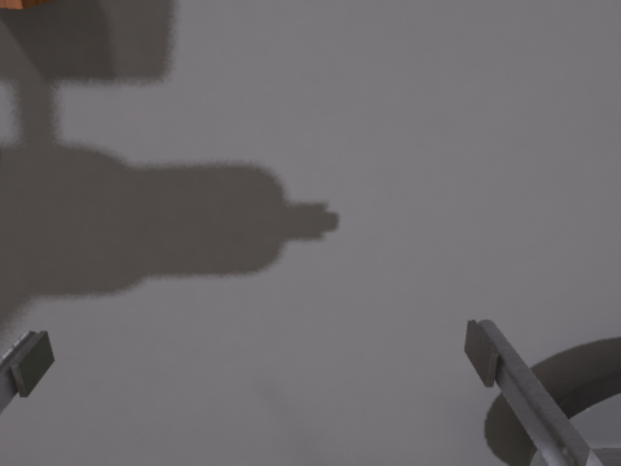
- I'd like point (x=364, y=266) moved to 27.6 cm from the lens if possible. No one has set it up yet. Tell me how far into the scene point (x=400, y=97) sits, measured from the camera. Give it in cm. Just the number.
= 17.6
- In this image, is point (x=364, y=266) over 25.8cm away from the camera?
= nope
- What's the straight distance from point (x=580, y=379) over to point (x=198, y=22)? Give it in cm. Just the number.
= 26.2
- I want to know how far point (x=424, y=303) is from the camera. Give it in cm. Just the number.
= 23.2
